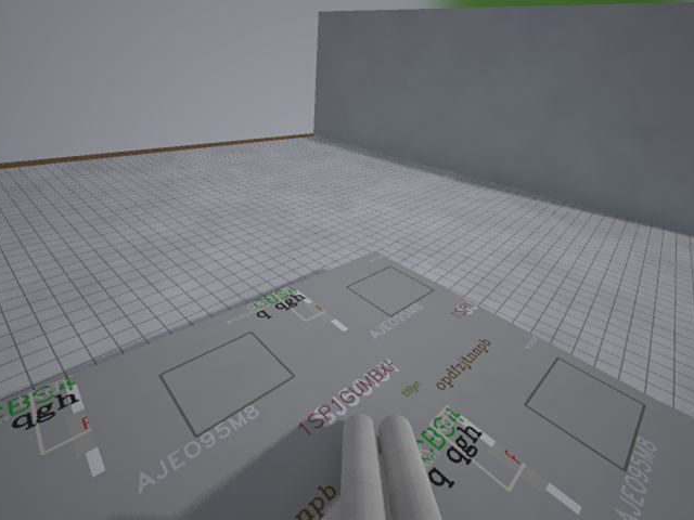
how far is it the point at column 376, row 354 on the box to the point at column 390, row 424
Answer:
Roughly 4.9 centimetres
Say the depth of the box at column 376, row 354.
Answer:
Roughly 16 centimetres
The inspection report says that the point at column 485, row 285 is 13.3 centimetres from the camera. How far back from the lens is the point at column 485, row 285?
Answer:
13.3 centimetres
